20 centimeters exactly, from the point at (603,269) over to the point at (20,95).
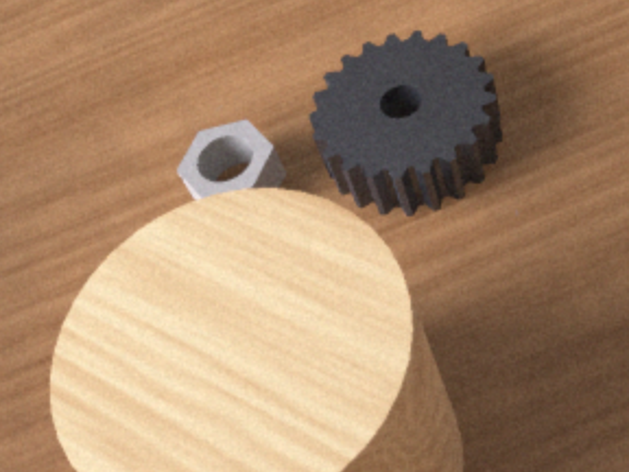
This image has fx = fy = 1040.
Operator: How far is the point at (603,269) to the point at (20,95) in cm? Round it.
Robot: 20 centimeters
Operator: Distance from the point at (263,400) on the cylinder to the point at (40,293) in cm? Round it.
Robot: Around 13 centimeters
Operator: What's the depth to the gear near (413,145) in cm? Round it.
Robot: Around 27 centimeters
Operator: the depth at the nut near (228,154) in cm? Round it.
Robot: Around 31 centimeters
